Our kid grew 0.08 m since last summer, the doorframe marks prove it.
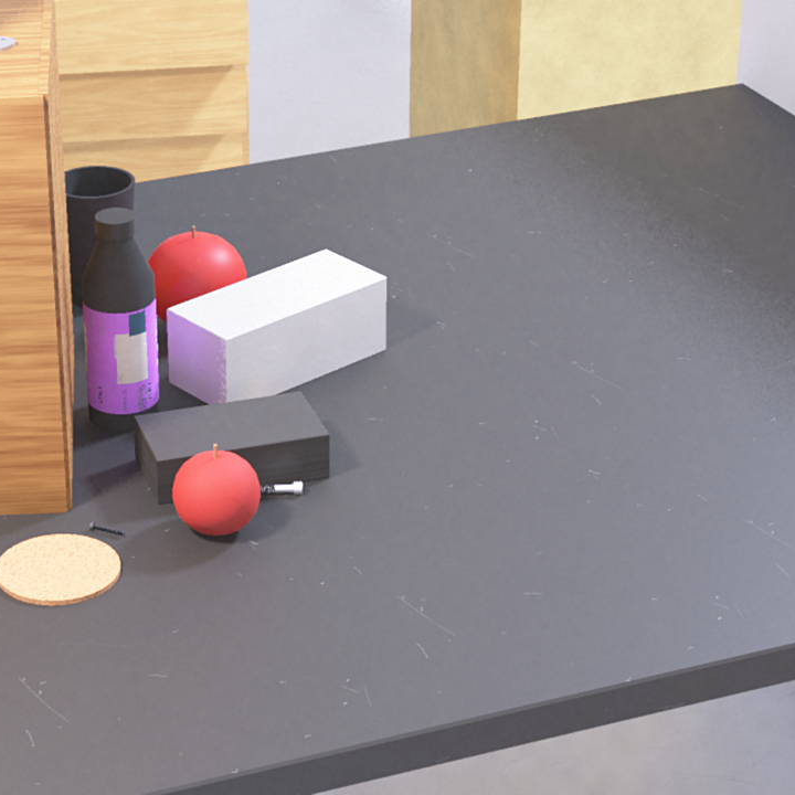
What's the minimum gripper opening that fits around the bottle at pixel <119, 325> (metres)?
0.05 m
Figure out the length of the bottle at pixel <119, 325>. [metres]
0.17 m
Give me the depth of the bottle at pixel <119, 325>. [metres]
1.82 m
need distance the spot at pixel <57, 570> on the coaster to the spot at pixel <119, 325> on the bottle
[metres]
0.22 m
